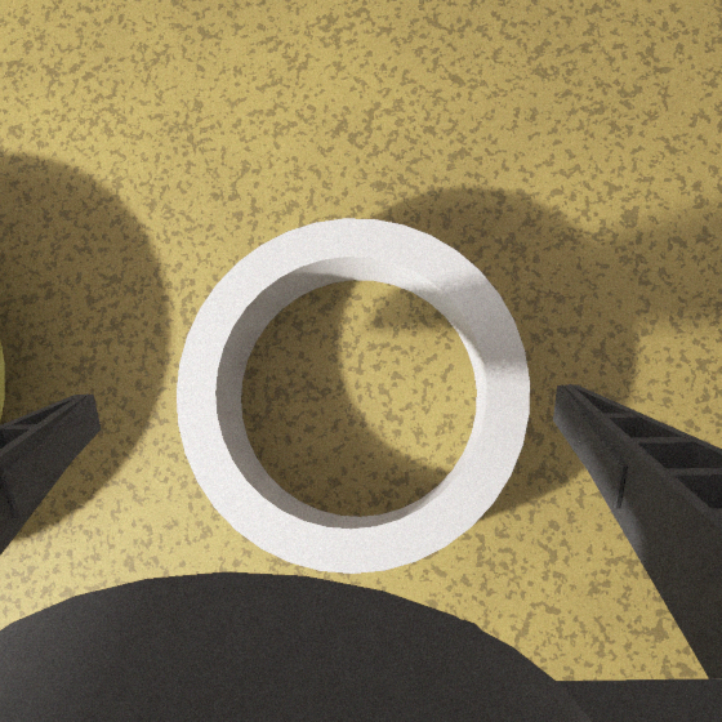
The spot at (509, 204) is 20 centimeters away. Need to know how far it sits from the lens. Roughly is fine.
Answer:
20 centimeters
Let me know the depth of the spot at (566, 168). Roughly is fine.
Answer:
20 centimeters
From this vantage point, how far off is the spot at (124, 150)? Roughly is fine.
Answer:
22 centimeters
